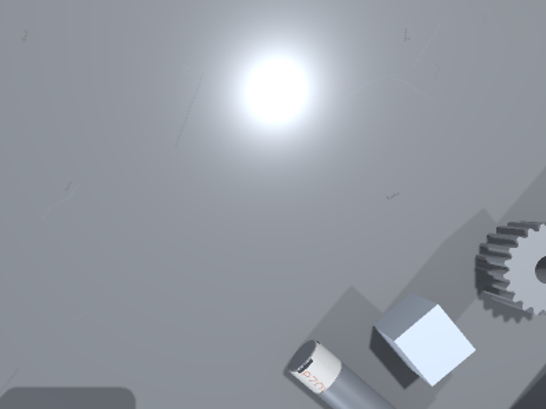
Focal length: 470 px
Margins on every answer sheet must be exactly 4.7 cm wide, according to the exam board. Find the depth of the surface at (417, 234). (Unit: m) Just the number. 0.22
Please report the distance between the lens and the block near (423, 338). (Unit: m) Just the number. 0.194
